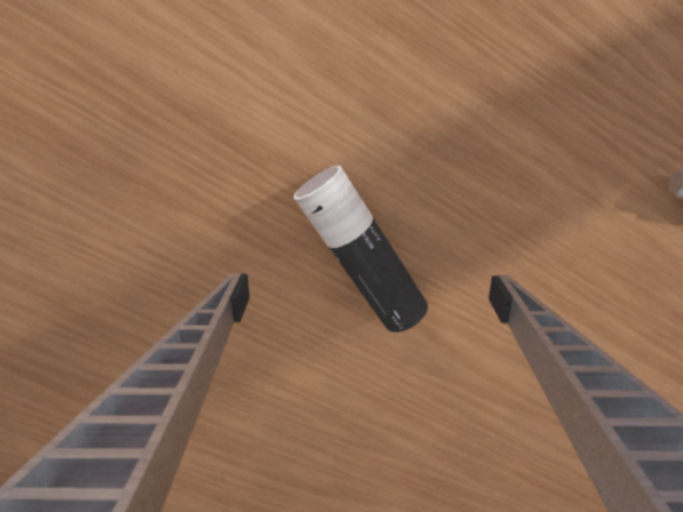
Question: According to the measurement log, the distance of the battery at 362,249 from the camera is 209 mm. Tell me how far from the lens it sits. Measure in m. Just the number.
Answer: 0.209

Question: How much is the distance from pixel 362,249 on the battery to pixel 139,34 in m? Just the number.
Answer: 0.133

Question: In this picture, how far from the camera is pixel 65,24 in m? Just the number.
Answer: 0.19

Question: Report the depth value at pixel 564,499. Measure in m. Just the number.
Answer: 0.33

